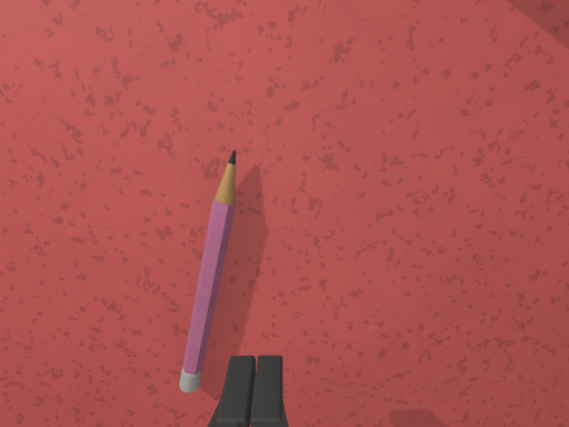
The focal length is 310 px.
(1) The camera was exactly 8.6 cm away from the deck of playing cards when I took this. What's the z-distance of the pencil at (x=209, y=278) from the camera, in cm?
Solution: The camera sees the pencil at (x=209, y=278) at a depth of 13 cm.
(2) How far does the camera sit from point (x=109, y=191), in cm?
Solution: Along the camera's viewing axis, point (x=109, y=191) is 12.9 cm out.
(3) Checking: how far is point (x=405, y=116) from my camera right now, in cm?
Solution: The depth of point (x=405, y=116) is 11.8 cm.
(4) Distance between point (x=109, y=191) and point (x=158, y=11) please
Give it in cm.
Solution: A straight line from point (x=109, y=191) to point (x=158, y=11) would be 7.1 cm long.
